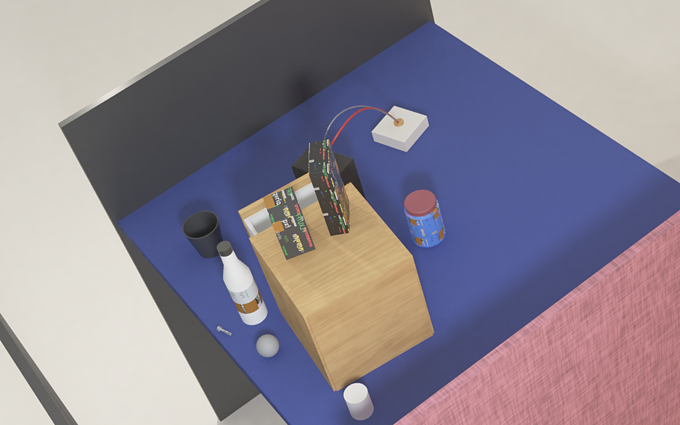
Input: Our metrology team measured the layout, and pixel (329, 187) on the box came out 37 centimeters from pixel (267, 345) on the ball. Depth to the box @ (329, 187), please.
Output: 207 centimeters from the camera.
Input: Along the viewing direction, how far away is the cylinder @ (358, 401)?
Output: Depth: 210 centimeters.
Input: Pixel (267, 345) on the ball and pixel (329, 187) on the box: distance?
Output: Straight line: 37 centimeters.
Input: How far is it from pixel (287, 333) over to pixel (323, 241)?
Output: It comes to 26 centimeters.
